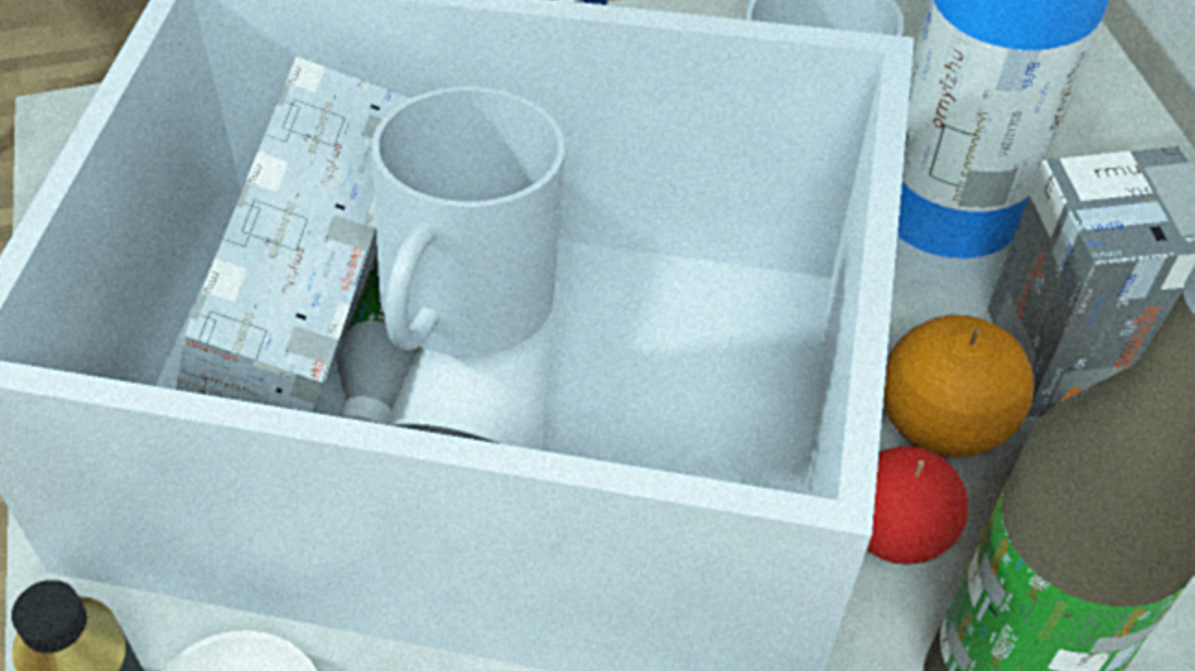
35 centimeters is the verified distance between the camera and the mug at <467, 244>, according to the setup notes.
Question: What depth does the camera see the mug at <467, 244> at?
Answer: 35 centimeters

